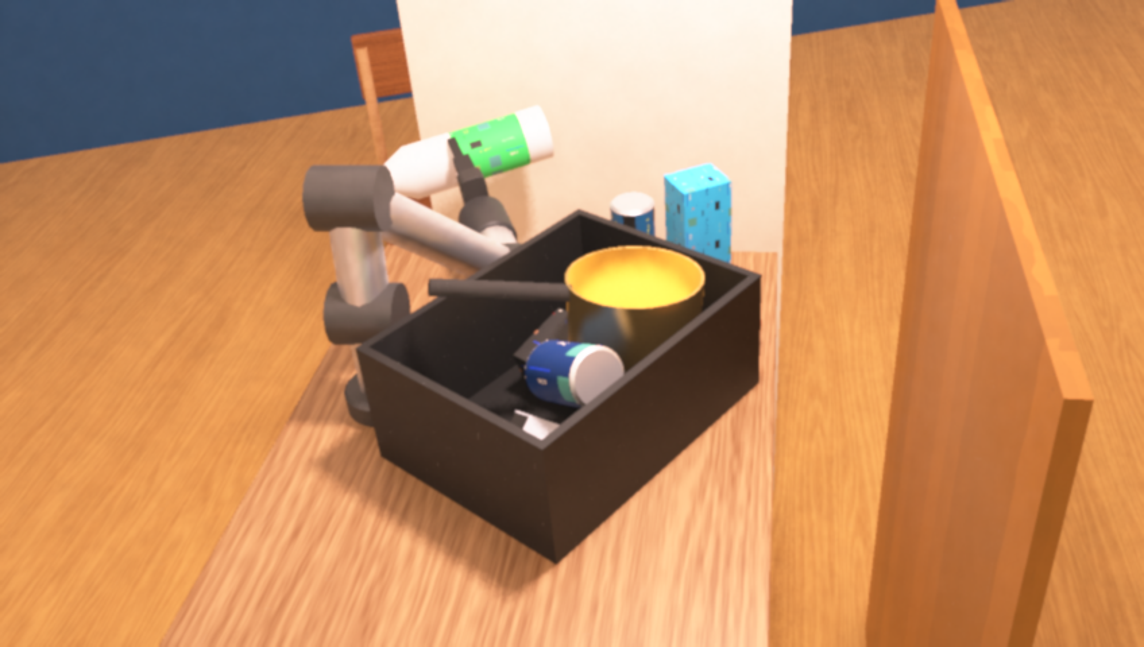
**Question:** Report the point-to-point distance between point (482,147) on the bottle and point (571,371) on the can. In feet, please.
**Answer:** 2.1

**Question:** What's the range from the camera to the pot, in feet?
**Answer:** 4.7

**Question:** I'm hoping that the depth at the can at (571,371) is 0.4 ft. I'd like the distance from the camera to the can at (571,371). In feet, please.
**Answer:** 4.1

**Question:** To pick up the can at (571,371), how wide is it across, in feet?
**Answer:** 0.2

